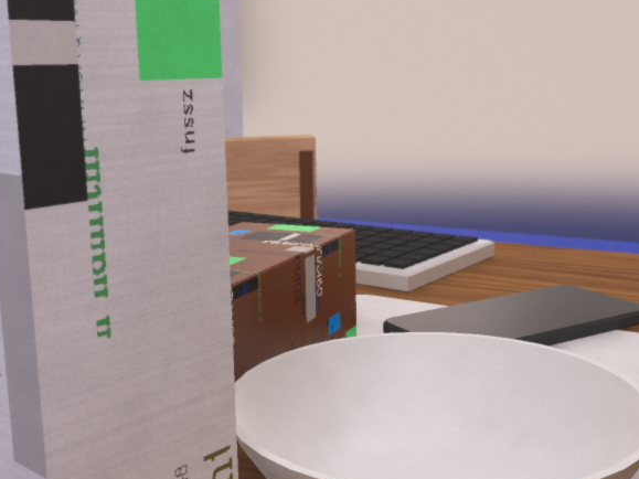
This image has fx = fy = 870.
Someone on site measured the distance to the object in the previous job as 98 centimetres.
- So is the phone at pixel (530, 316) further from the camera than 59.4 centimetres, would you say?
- No.
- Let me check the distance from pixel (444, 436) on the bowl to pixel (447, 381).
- 2.5 centimetres.
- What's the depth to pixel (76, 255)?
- 18.4 centimetres.
